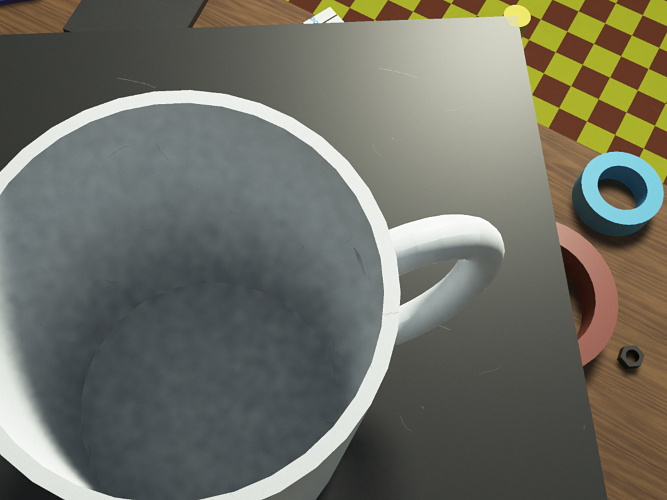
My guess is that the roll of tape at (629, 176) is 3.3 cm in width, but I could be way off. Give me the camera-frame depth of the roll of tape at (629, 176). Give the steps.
Real size ≈ 5.6 cm
Edge pixels: (586, 224), (647, 163)
Size in pixels = √((647 − 586)² + (224 − 163)²) = 86 px
Focal length ≈ 850 px
Depth = focal length × real size / size in pixels = 850 × 5.6 / 86 = 55.3 cm
